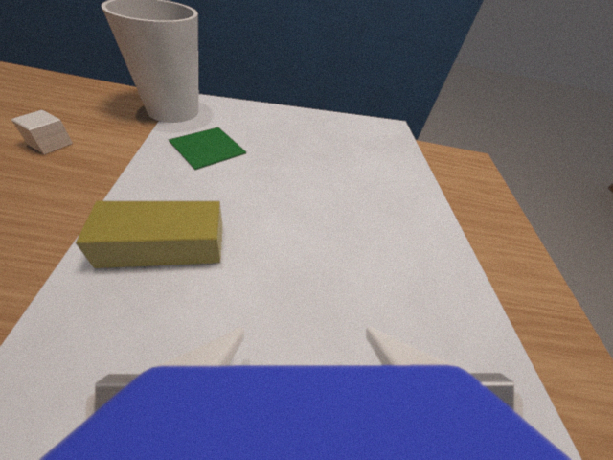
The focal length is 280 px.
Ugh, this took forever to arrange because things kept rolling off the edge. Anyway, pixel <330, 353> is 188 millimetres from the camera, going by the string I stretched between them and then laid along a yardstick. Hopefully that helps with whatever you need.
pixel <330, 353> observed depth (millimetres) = 188
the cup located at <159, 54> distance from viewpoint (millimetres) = 287
